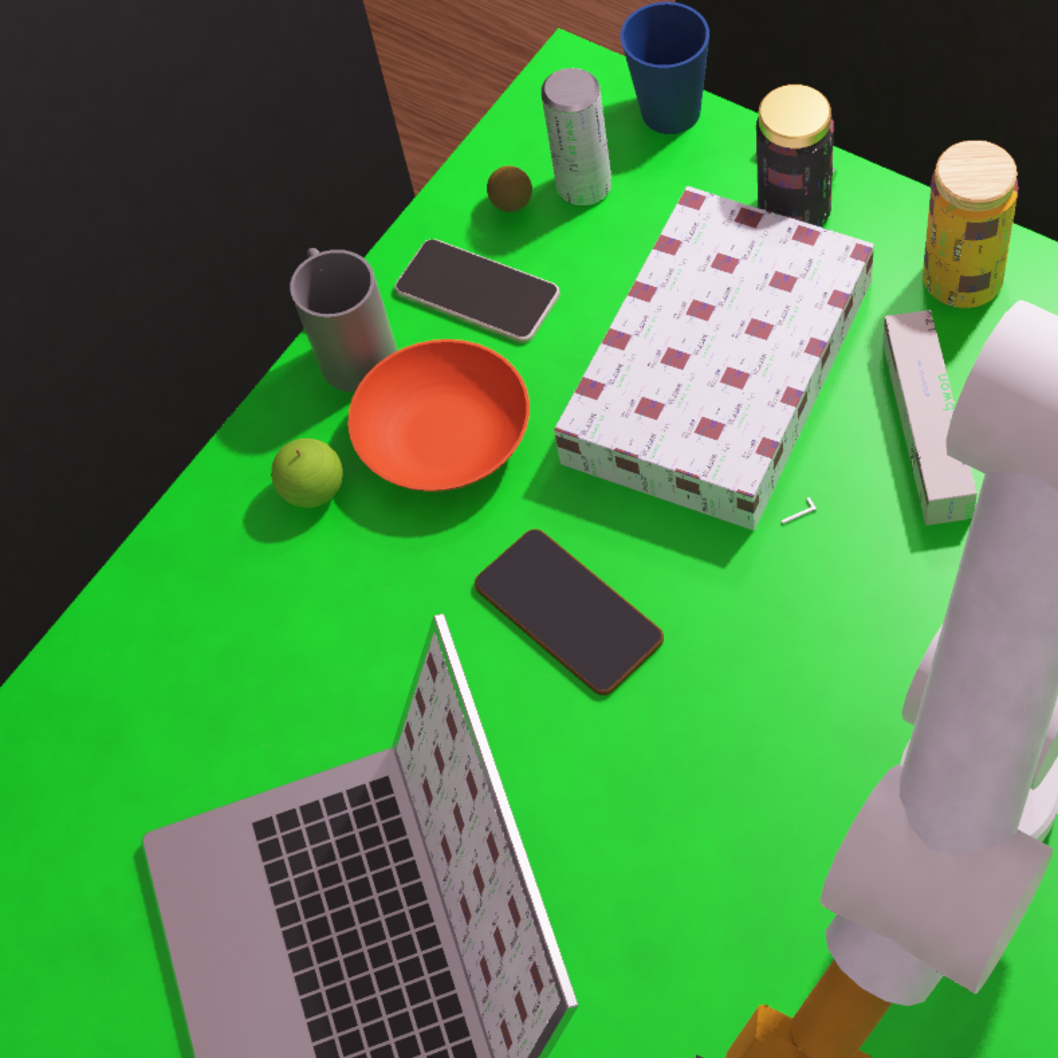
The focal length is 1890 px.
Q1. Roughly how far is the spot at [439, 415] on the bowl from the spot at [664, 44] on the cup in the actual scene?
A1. 0.44 m

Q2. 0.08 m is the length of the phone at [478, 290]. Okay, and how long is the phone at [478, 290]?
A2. 0.08 m

